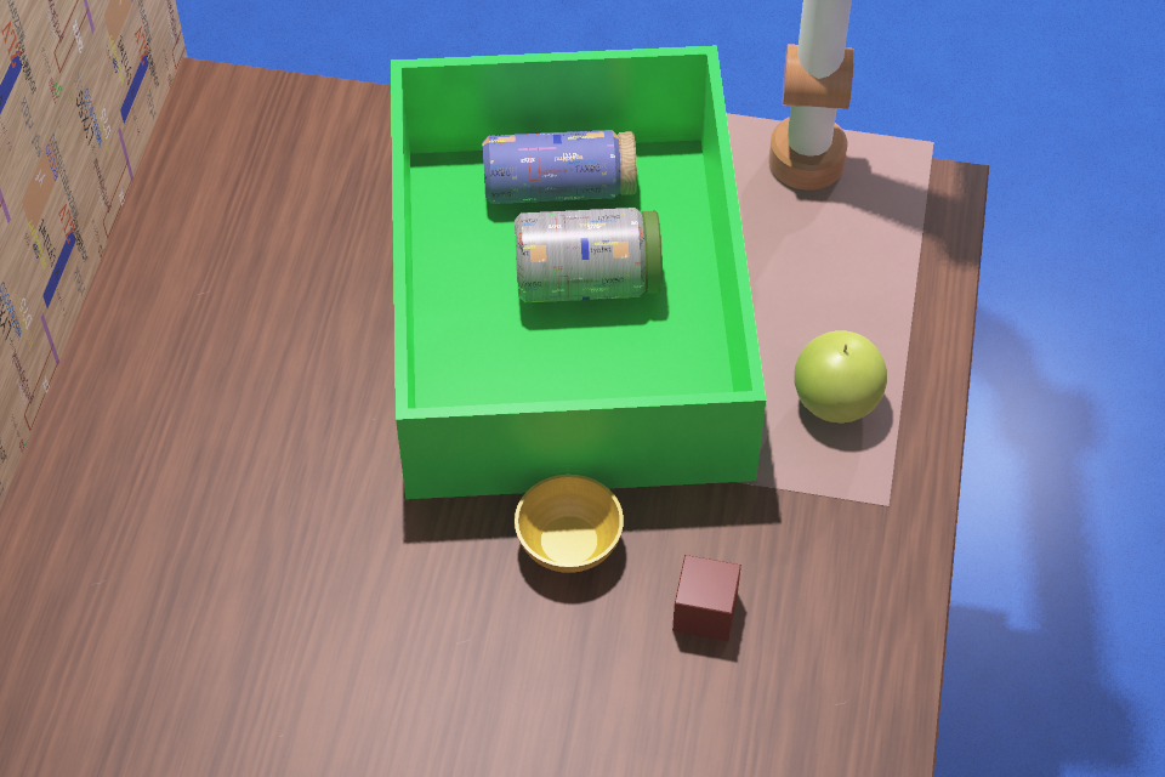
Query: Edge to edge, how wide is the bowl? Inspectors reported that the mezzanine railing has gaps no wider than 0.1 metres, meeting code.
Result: ~0.09 metres.
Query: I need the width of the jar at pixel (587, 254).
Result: ~0.08 metres.
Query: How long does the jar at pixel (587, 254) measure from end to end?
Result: ~0.13 metres.
